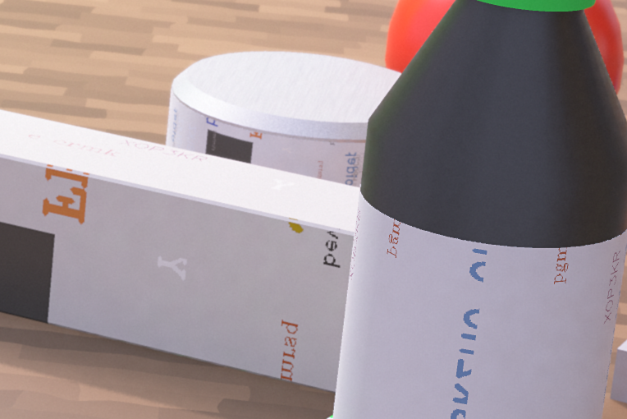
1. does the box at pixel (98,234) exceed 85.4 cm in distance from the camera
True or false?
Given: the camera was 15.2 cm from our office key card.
false
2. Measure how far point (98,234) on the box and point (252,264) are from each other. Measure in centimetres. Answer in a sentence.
Point (98,234) on the box and point (252,264) are 4.3 cm apart.
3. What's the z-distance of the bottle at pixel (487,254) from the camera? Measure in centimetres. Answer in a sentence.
In camera coordinates, the bottle at pixel (487,254) has a depth of 55.7 cm.
